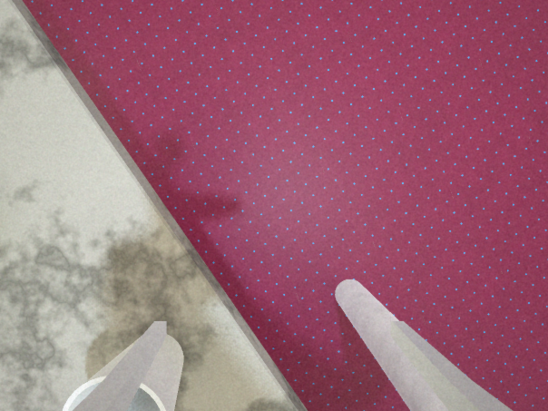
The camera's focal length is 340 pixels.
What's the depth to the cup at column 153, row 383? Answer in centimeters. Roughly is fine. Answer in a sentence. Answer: I'd say 21 centimetres.
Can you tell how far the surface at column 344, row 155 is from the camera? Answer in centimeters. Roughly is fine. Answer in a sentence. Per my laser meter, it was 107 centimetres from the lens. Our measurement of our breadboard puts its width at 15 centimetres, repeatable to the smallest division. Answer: The camera is 107 centimetres from the surface at column 344, row 155.
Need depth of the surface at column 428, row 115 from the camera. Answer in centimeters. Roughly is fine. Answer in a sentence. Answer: That's 107 centimetres.
